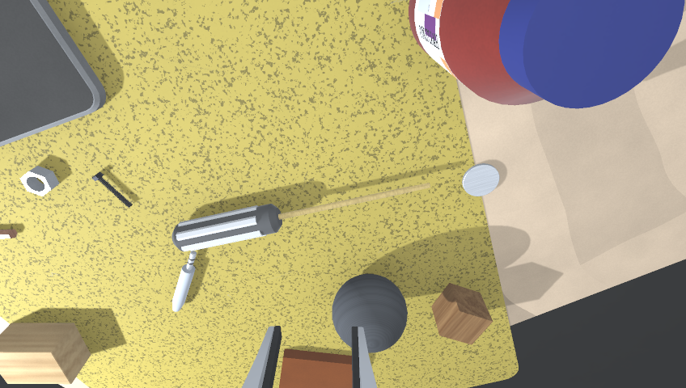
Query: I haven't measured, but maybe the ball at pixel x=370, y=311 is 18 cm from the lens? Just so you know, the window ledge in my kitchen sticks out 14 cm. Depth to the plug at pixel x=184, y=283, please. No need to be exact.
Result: About 22 cm
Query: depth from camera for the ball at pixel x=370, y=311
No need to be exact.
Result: About 19 cm
